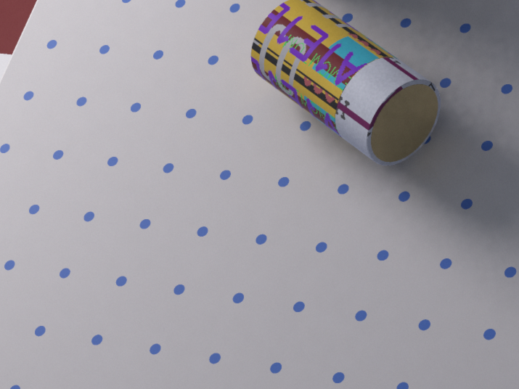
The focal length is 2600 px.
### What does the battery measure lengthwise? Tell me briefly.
Around 55 millimeters, longest side.

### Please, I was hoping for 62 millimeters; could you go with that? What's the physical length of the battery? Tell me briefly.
Around 55 millimeters, longest side.

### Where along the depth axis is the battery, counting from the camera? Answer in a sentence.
It's roughly 689 millimeters from the lens.

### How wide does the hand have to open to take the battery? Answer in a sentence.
I'd estimate 26 millimeters.

